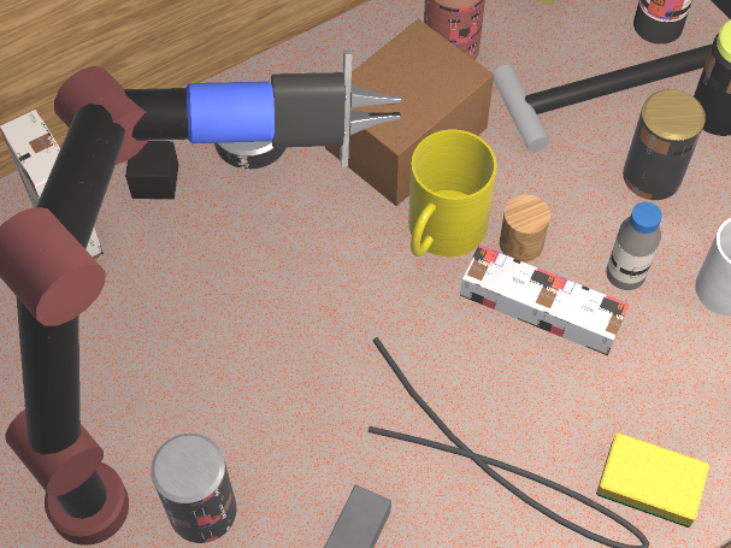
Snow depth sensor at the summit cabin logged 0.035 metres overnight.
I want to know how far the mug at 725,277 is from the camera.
1.268 metres
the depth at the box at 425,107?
1.338 metres
